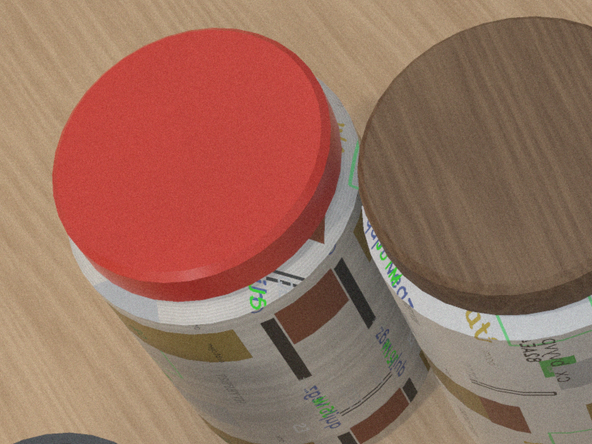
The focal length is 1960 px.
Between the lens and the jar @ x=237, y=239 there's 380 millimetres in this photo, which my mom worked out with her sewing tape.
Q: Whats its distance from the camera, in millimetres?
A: 380 millimetres
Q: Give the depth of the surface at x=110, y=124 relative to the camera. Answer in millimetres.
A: 402 millimetres
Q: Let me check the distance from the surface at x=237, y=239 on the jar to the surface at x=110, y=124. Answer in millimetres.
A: 41 millimetres
